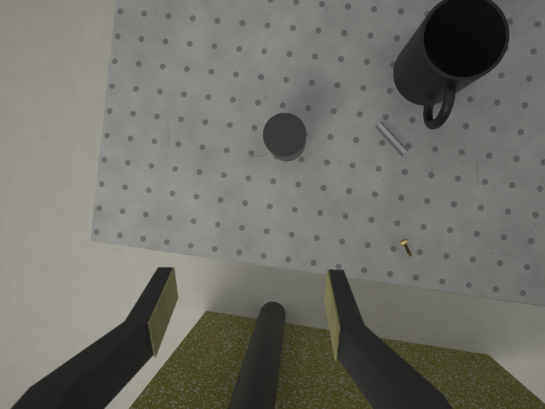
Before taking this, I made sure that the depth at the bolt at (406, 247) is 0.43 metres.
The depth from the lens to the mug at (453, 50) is 0.42 metres.
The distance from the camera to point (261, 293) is 1.25 metres.
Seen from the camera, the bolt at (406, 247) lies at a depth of 0.43 metres.
